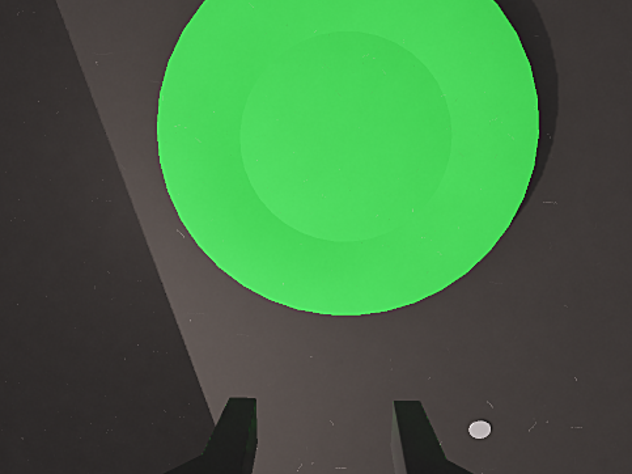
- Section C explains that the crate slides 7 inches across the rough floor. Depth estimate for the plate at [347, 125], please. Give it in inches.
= 15.1
